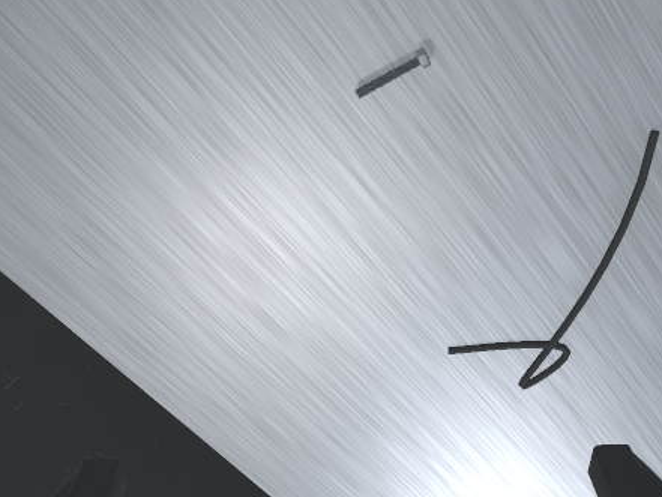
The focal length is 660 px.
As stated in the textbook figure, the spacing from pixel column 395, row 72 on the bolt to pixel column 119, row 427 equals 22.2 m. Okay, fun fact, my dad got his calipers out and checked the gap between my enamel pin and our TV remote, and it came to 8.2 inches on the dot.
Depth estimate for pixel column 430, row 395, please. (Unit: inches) 19.1 inches.
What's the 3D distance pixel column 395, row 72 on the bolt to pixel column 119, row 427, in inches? It looks closer to 22.2 inches, so I'd double-check that 22.2 m.
